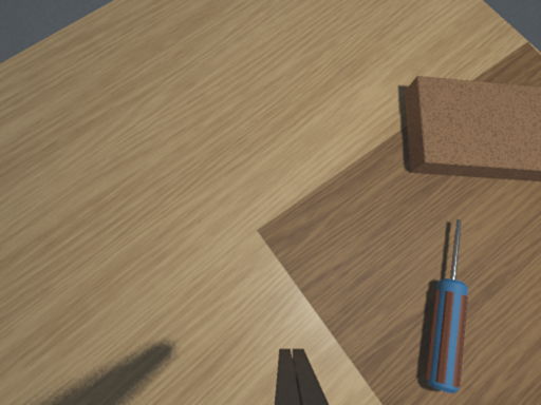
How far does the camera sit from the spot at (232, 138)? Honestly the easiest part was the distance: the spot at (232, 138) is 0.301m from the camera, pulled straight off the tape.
The answer is 0.301m.
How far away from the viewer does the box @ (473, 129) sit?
Depth: 0.296m.
